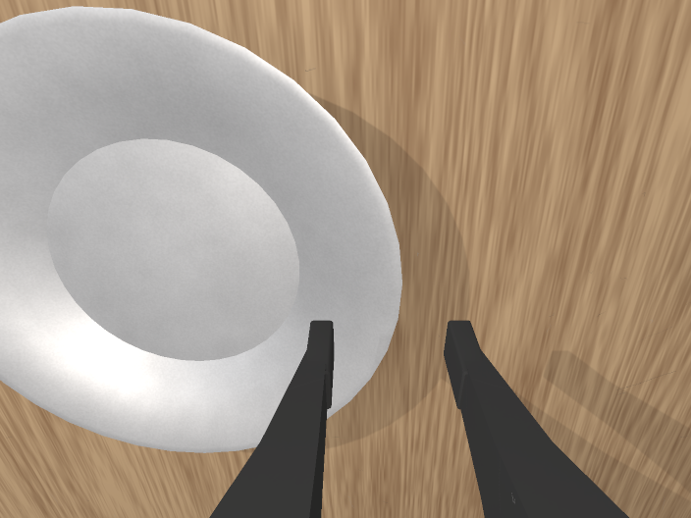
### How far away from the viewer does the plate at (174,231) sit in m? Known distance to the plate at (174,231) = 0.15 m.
0.15 m

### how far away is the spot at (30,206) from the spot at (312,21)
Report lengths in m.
0.111 m

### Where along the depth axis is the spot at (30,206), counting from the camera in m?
0.145 m

